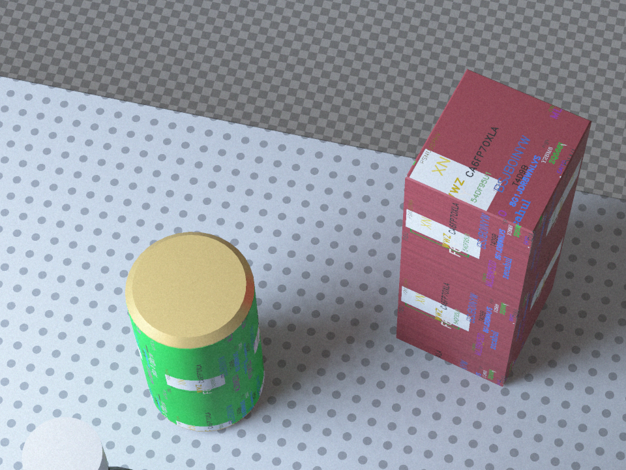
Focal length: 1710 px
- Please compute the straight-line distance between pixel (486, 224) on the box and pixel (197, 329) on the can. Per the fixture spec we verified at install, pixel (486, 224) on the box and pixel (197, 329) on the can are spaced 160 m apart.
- Roughly 155 millimetres. The 160 m figure must have the wrong number or unit.
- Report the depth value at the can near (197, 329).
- 859 millimetres
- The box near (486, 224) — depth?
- 823 millimetres
